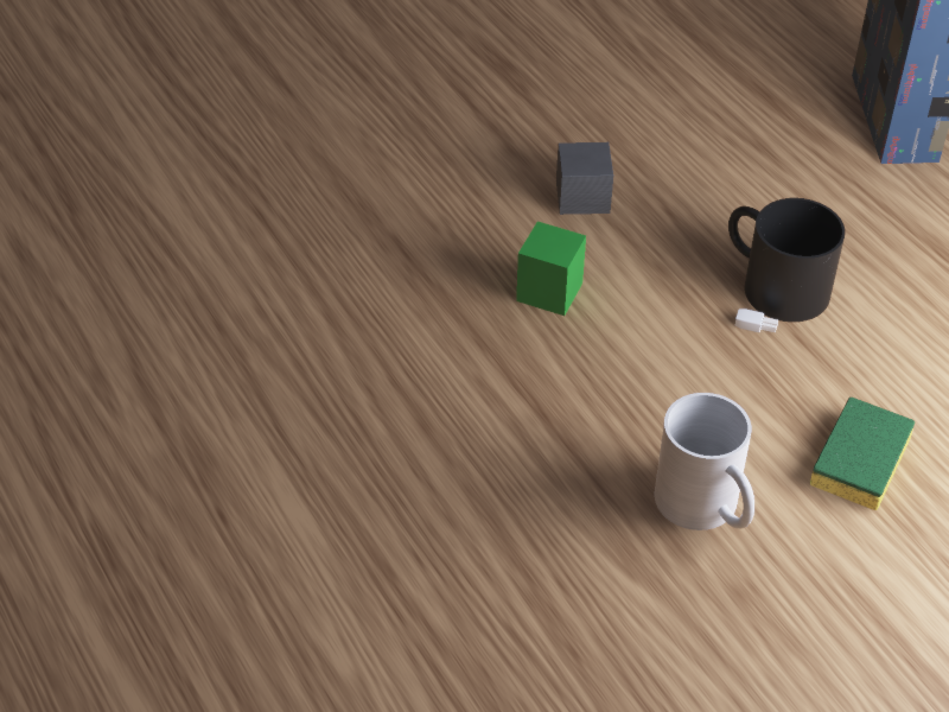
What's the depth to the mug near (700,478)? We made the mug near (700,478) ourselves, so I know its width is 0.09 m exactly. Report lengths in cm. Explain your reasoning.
True size ≈ 9.0 cm (your figure)
Endpoints: (658, 461), (744, 461)
Size in pixels = 744 - 658 = 86 px
Focal length ≈ 1700 px
Distance from the camera = focal length * true size / size in pixels = 1700 * 9.0 / 86 = 177.9 cm
